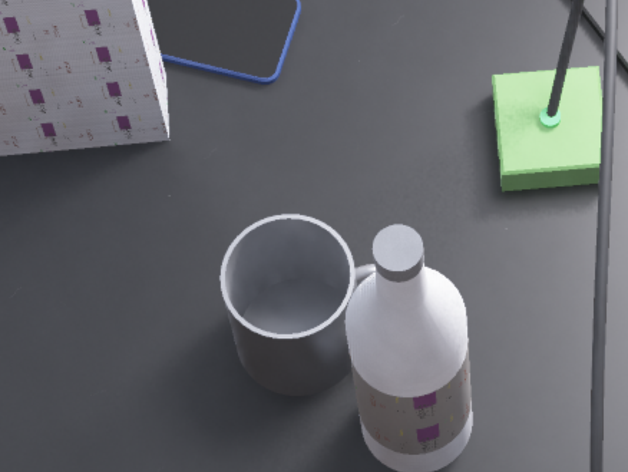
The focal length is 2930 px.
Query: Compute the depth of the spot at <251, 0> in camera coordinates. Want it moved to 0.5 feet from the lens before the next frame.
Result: Roughly 7 feet.
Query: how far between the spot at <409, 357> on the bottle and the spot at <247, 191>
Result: Roughly 1 foot.
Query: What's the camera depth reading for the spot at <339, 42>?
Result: Roughly 7 feet.
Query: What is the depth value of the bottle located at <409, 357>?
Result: Roughly 5.9 feet.
